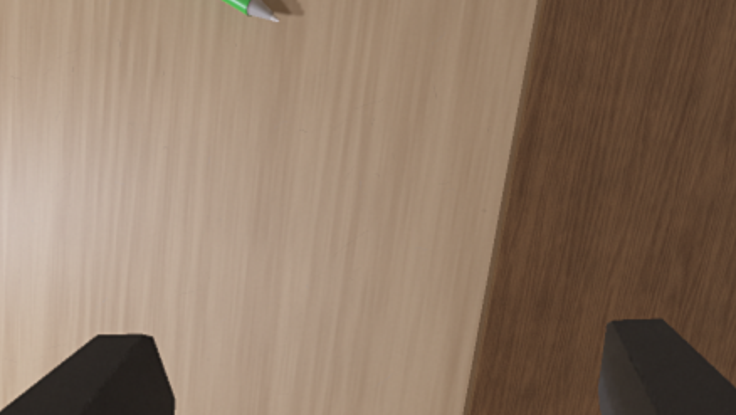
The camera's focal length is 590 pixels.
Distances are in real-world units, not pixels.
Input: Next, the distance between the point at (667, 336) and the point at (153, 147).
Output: approx. 27.7 cm
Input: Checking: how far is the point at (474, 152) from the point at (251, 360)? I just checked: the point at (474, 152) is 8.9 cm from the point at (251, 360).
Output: 8.9 cm
